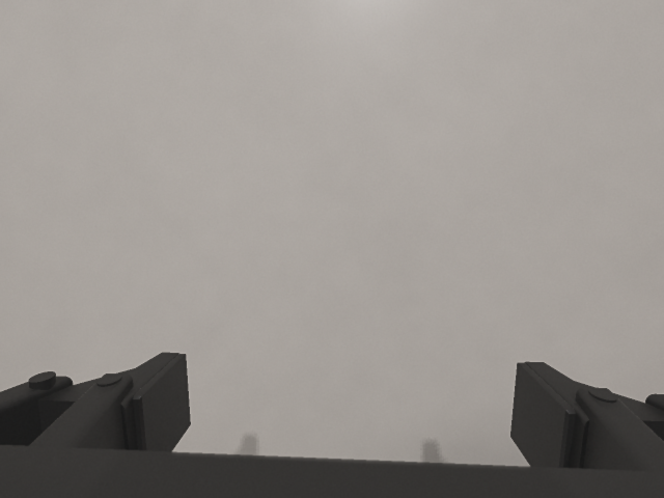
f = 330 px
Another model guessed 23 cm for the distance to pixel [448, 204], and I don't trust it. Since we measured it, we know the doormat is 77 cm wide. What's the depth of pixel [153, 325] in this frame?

Estimated at 19.6 cm.

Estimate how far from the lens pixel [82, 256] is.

Looks like 19.2 cm.

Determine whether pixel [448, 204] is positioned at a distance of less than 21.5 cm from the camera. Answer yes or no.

Yes

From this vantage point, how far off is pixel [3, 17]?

Looks like 17.6 cm.

